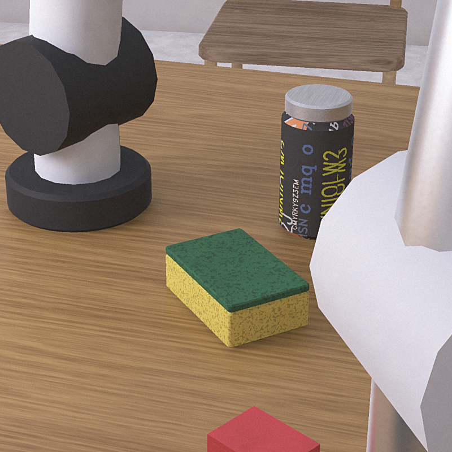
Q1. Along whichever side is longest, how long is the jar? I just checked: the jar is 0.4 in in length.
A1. I think there's been a mix-up: it looks like 5.1 in, not 0.4 in.

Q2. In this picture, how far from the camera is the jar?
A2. roughly 36.6 in

